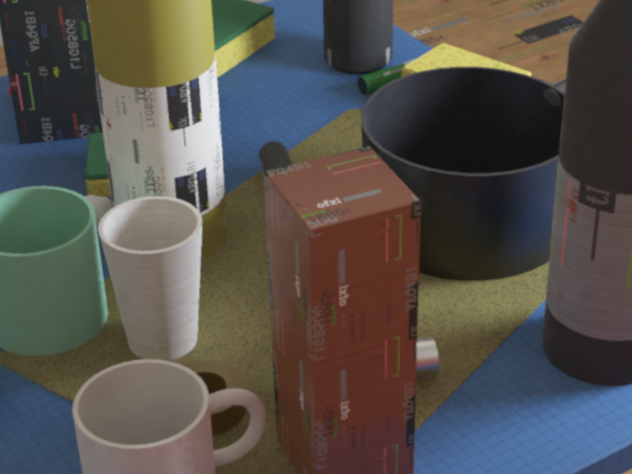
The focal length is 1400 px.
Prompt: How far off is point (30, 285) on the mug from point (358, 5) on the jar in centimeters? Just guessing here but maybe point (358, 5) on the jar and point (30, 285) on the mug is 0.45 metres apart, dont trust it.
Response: 47.7

